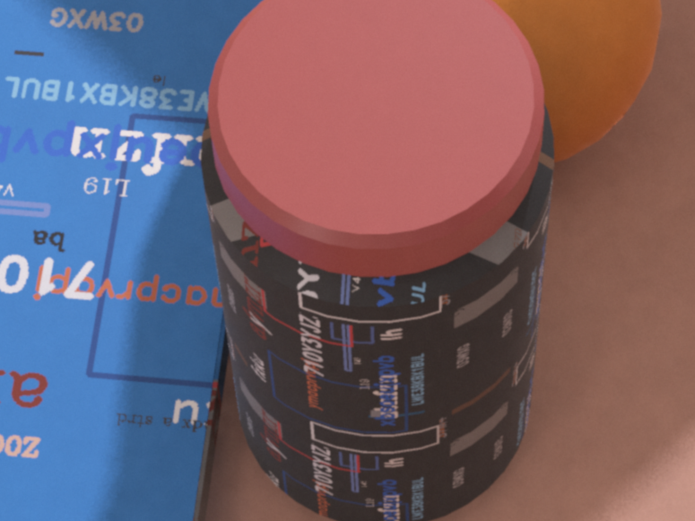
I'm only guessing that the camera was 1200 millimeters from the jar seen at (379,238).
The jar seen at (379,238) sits 452 millimeters from the camera.
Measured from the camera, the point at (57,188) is 601 millimeters away.
